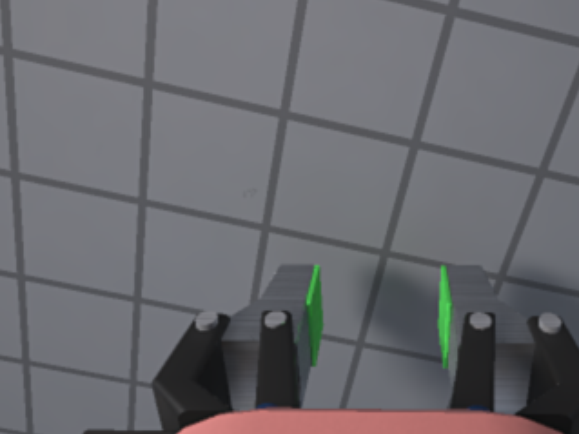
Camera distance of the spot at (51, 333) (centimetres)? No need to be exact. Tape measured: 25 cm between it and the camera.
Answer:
Relative to the camera, the spot at (51, 333) sits at a depth of 25 cm.
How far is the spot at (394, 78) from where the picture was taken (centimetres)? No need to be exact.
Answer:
The camera is separated from the spot at (394, 78) by 16 cm.
